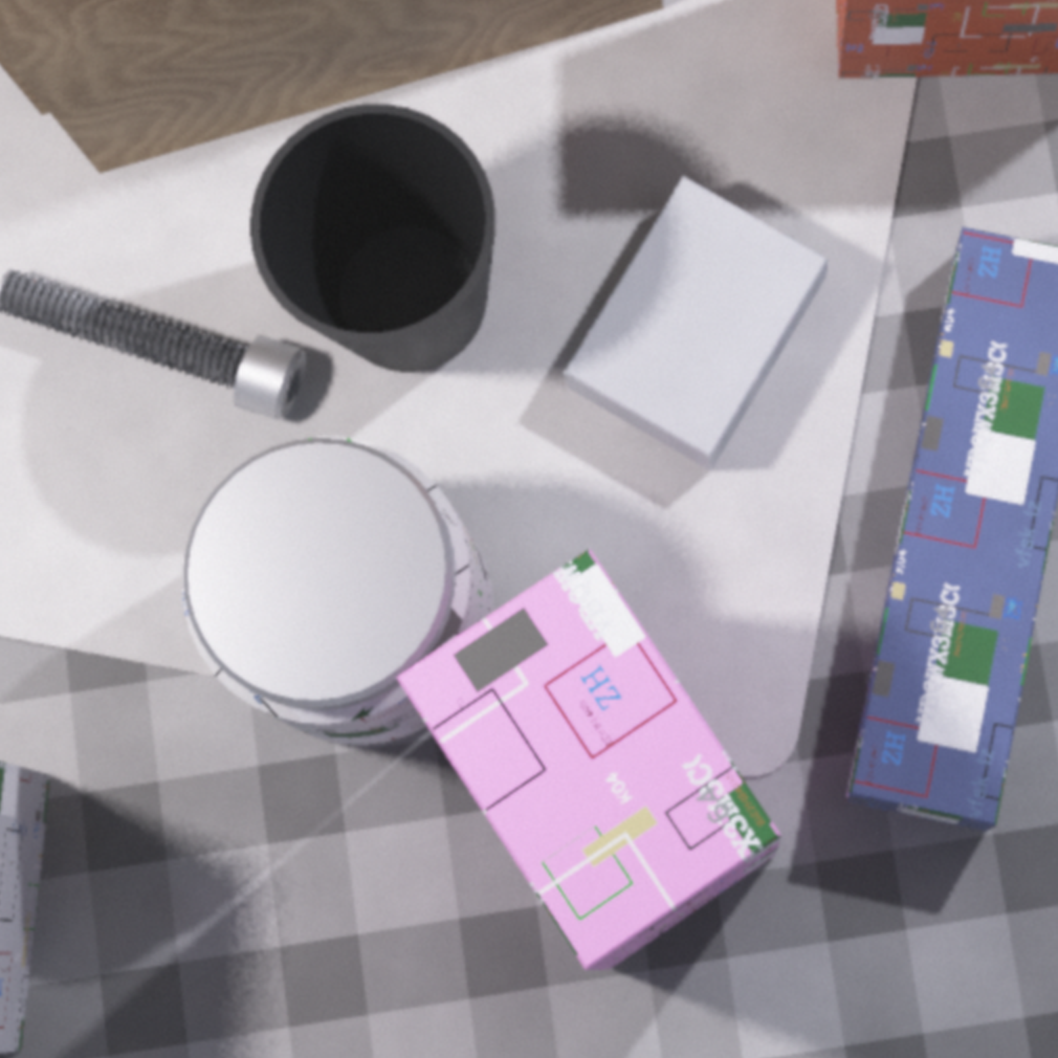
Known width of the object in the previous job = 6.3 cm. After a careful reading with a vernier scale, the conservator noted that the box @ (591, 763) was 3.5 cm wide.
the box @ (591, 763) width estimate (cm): 3.5
